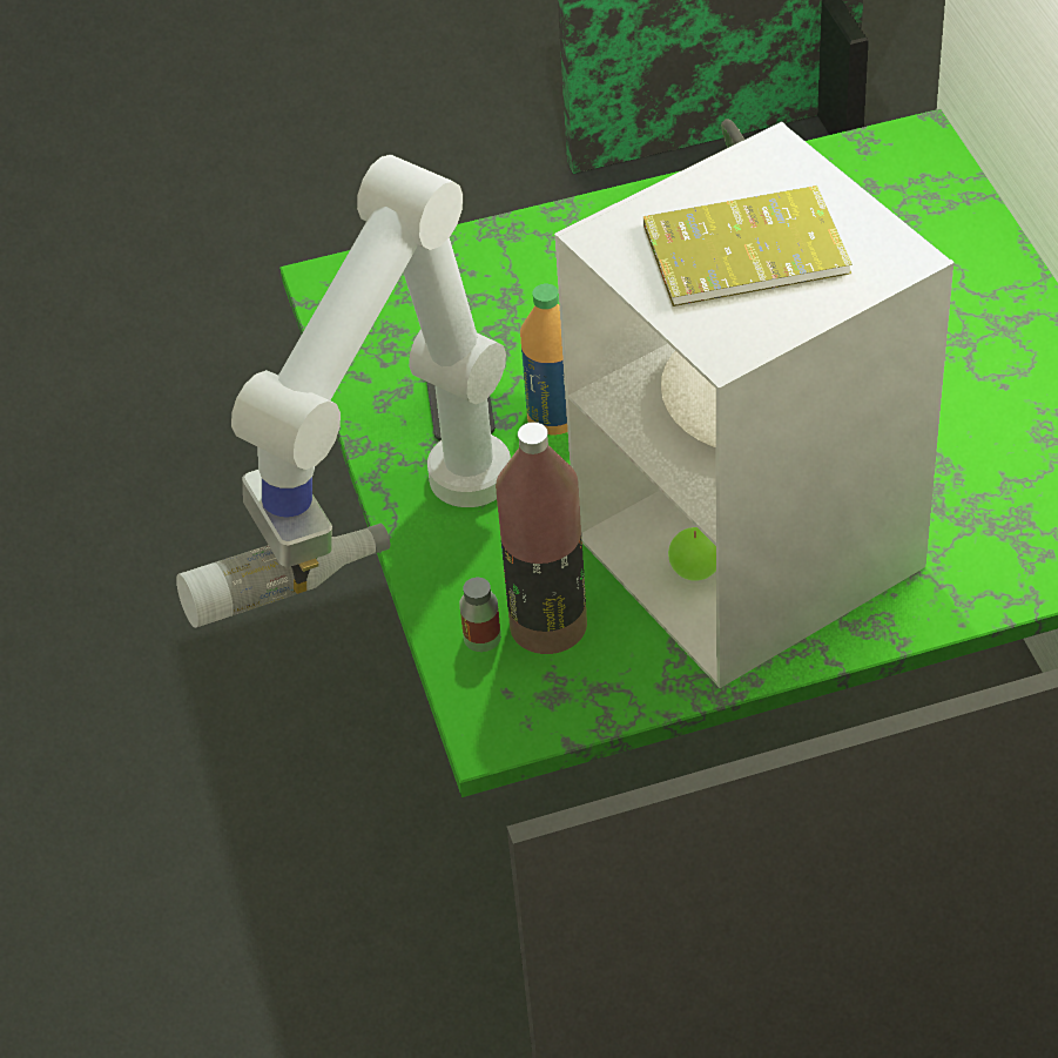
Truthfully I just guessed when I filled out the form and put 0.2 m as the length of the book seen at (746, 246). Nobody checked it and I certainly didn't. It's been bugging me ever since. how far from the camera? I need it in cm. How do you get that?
True size ≈ 18.6 cm
Opposite edges: (657, 261), (835, 229)
Size in pixels = √((835 - 657)² + (261 - 229)²) = 181 px
Focal length ≈ 2460 px
Distance = focal length × true size / size in pixels = 2460 × 18.6 / 181 = 252.8 cm
